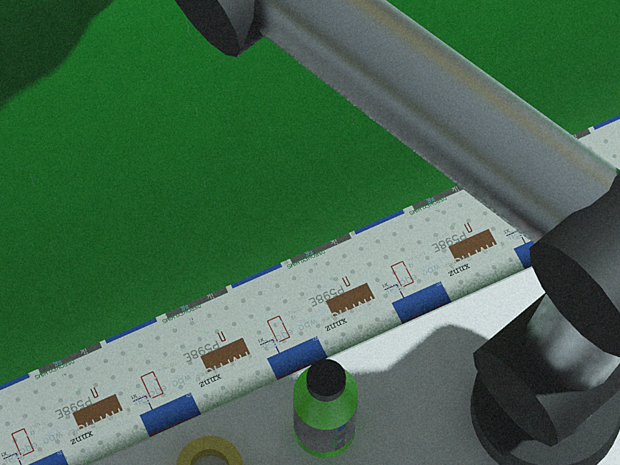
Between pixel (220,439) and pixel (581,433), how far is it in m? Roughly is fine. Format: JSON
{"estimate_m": 0.3}

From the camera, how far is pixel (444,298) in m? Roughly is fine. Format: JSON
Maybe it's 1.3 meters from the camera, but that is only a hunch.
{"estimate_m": 2.5}

